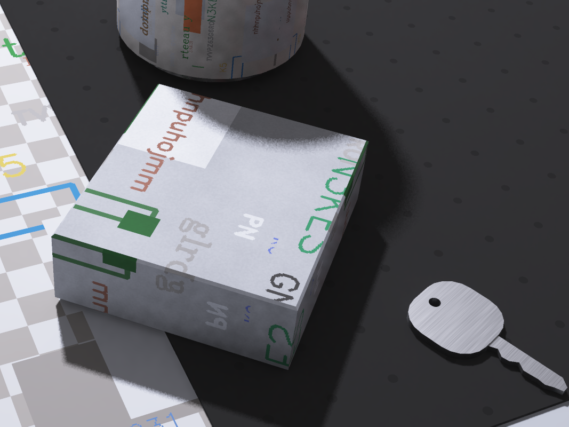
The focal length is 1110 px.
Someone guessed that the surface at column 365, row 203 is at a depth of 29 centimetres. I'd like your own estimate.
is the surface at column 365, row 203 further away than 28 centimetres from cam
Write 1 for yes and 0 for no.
1

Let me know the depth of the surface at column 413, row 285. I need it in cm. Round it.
37 centimetres

